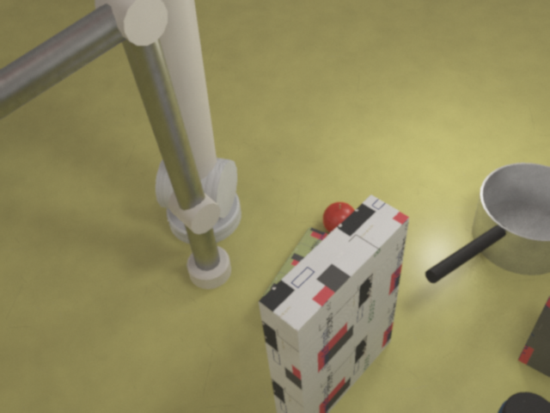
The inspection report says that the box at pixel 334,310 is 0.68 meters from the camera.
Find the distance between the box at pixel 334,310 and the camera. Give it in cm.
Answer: 68 centimeters
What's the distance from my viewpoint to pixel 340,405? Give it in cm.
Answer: 87.9 centimeters
